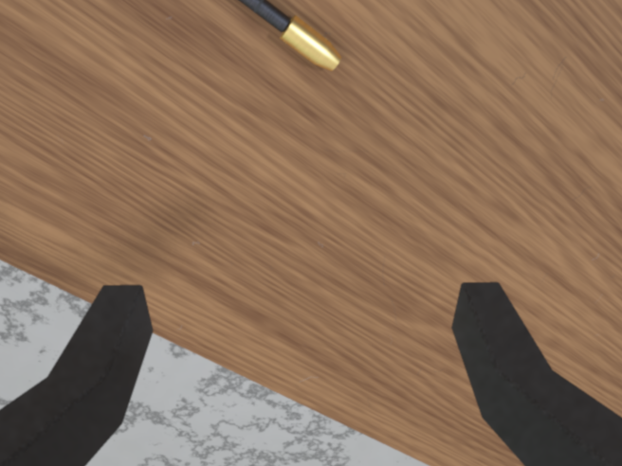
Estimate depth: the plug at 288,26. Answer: 19.4 cm.
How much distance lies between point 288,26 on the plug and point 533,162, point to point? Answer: 12.6 cm.
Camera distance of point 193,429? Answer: 165.6 cm.
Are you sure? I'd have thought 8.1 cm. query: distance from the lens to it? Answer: 165.6 cm.
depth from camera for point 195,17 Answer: 20 cm.
